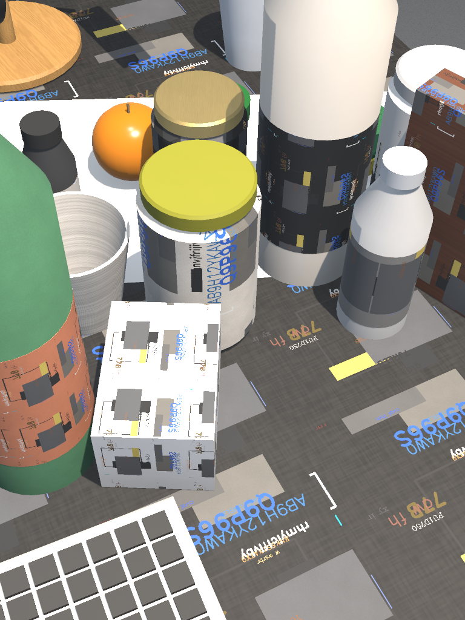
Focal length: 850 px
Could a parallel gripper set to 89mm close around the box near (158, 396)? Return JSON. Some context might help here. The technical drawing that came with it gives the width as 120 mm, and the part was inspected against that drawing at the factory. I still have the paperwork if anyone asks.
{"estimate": false}
